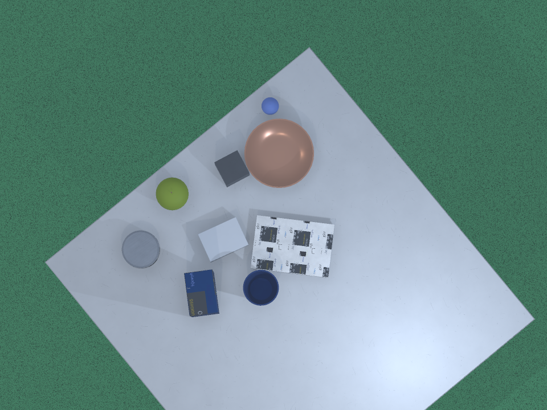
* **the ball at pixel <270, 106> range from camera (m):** 4.68
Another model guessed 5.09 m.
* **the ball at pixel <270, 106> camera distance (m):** 4.68
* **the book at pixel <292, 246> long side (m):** 0.17
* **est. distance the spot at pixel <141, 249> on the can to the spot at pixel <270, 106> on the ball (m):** 0.44
